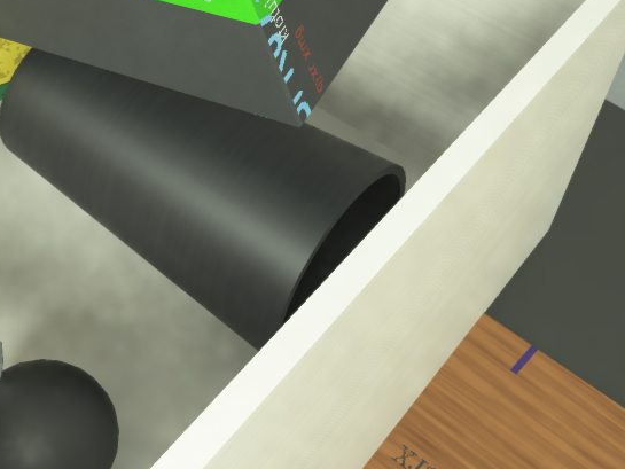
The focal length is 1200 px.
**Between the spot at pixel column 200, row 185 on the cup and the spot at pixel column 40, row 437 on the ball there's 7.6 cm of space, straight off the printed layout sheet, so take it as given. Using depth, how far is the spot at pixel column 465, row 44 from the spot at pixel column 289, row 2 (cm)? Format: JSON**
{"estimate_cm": 12.1}

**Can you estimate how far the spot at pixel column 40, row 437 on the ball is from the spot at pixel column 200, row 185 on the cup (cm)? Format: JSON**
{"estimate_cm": 7.6}

